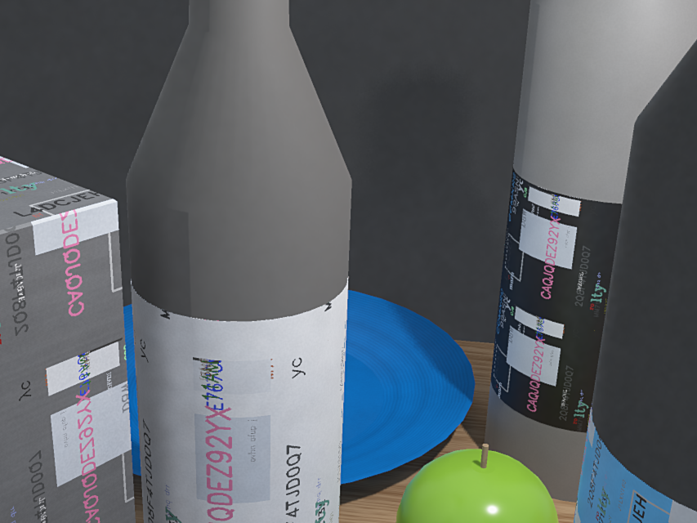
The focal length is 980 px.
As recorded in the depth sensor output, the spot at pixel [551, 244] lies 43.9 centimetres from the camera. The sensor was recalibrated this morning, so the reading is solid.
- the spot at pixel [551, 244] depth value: 43.9 centimetres
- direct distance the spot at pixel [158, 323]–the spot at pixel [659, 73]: 22.5 centimetres
